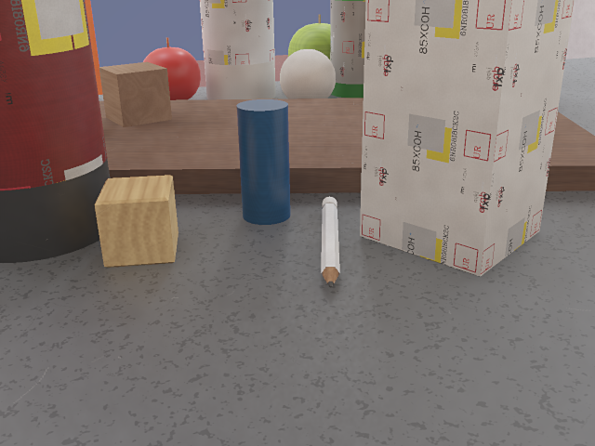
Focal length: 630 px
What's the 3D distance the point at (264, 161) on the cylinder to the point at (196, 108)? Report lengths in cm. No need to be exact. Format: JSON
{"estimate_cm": 24}
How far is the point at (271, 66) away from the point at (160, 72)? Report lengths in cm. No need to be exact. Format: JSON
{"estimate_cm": 18}
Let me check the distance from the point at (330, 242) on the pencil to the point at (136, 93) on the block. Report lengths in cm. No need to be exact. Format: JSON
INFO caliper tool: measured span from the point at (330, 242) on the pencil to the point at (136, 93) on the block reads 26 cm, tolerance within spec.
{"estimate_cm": 26}
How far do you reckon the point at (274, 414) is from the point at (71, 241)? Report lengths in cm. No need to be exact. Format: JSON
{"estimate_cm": 17}
